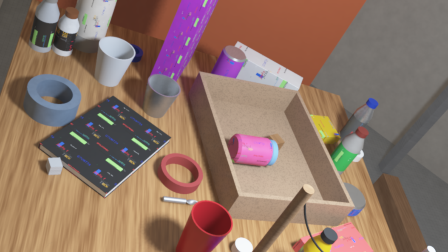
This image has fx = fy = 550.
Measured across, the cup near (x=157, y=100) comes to 6.9 cm.
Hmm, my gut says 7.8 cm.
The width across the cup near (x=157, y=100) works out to 6.9 cm.
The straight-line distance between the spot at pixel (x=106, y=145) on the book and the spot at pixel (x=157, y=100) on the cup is 17.7 cm.
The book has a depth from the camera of 115.2 cm.
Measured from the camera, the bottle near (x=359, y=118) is 148.9 cm away.
